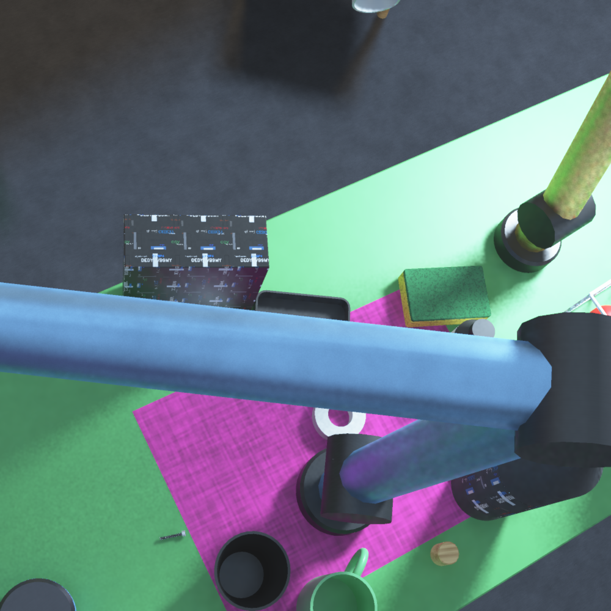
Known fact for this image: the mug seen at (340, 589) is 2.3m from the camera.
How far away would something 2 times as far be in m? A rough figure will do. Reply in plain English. That comes to 4.6m.
